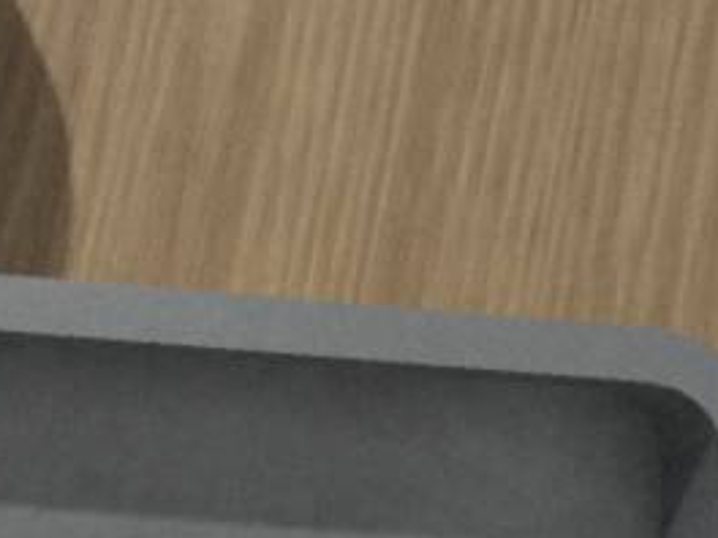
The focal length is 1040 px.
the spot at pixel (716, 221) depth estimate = 7 in
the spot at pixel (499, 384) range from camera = 6 in
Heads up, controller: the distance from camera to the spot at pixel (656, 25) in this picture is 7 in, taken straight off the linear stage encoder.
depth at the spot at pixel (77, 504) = 6 in
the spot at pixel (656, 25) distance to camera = 7 in
